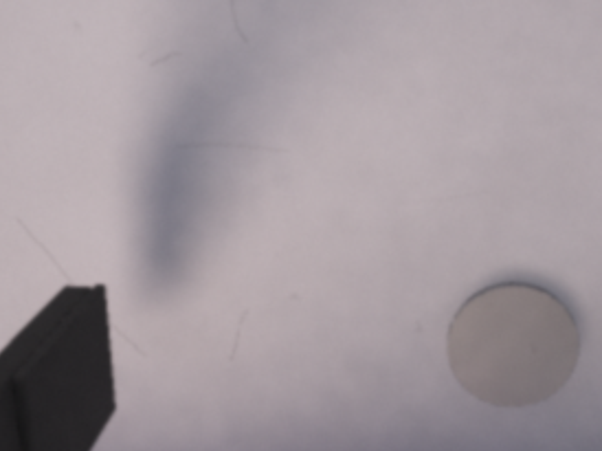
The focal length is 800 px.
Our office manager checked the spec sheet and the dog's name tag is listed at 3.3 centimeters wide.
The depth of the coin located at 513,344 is 14 centimeters.
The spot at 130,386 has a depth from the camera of 16 centimeters.
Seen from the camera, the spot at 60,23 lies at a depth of 14 centimeters.
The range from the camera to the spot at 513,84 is 13 centimeters.
